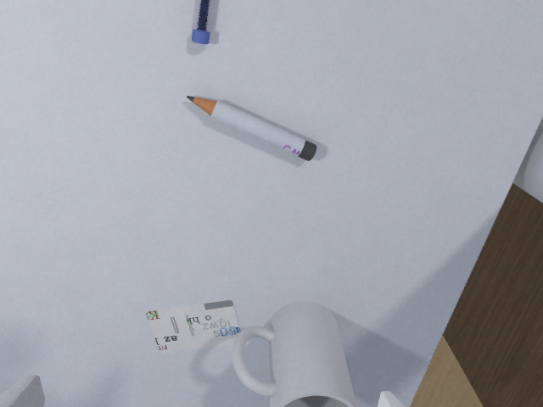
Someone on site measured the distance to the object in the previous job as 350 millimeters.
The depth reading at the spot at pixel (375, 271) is 386 millimeters.
